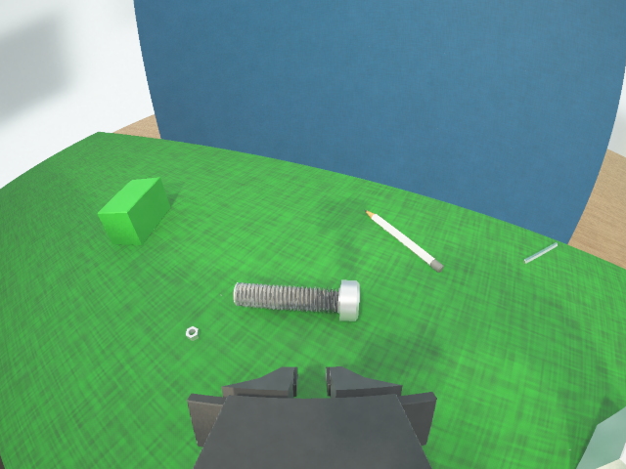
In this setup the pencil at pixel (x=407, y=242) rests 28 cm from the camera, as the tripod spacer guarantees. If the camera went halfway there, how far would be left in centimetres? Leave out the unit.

14

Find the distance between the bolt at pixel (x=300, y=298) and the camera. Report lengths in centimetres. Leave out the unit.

21.3

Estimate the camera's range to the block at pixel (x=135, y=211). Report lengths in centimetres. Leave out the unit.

29.2

